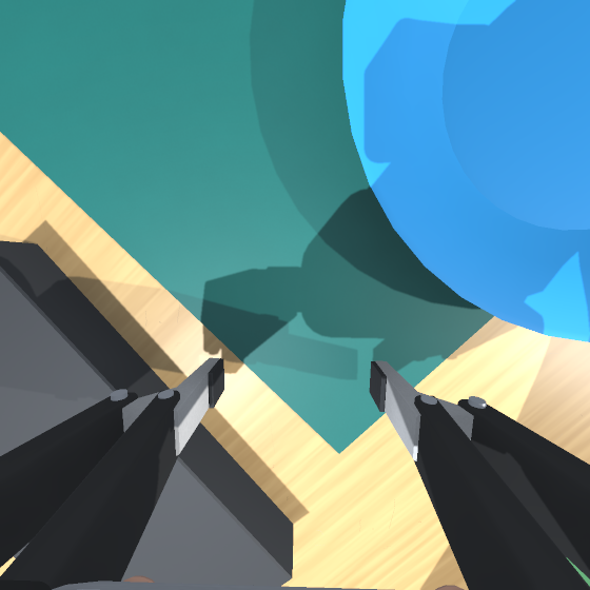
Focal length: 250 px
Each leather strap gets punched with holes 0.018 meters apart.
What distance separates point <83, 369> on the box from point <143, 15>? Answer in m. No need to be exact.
roughly 0.15 meters
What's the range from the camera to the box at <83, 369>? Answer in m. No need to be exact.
It's roughly 0.1 meters from the lens.
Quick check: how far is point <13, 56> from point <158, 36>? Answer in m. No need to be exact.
~0.07 meters
